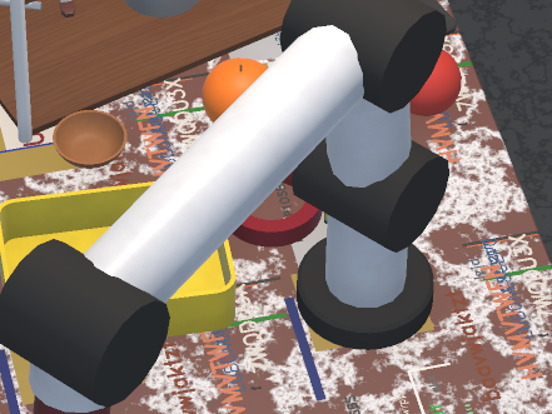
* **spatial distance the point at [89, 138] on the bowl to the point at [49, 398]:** 0.68 m
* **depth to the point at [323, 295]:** 3.48 m
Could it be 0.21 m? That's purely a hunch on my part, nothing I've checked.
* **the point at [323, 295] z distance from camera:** 3.48 m
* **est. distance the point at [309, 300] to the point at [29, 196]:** 0.31 m
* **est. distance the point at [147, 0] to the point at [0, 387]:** 0.54 m
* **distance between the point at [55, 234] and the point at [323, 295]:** 0.3 m
